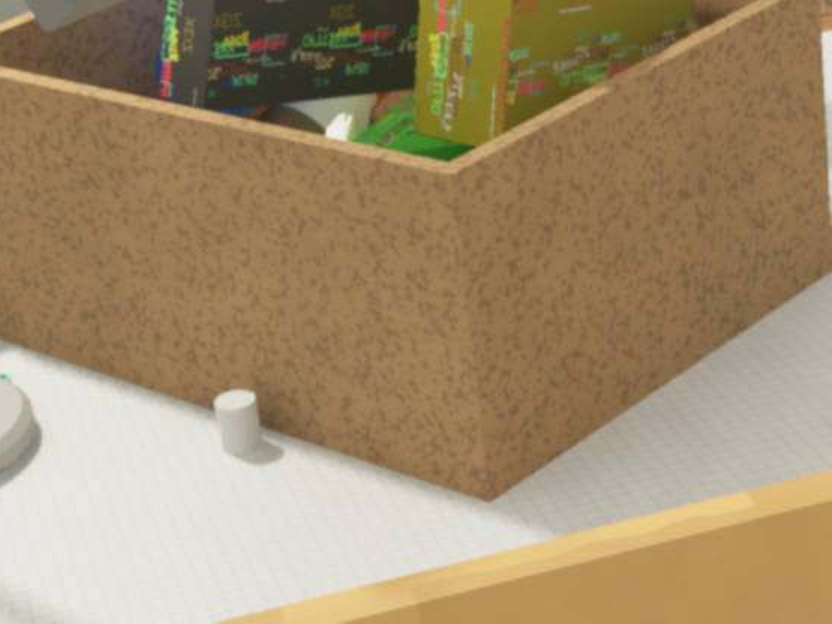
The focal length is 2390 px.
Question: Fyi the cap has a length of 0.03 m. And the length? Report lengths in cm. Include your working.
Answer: Real span ≈ 3.0 cm (from the question)
There's nothing to calculate: the length is 3.0 cm.
